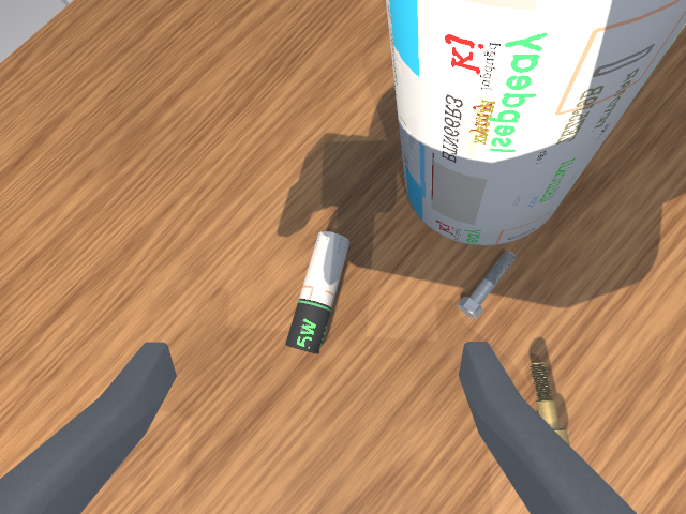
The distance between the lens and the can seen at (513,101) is 3.2 inches.
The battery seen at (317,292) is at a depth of 6.1 inches.
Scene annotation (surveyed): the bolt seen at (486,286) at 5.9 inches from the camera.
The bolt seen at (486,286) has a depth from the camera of 5.9 inches.
